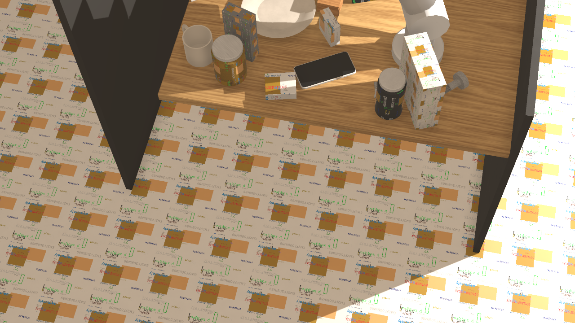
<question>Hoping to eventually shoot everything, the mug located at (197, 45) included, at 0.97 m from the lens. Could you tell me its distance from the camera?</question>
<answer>Roughly 2.53 m.</answer>
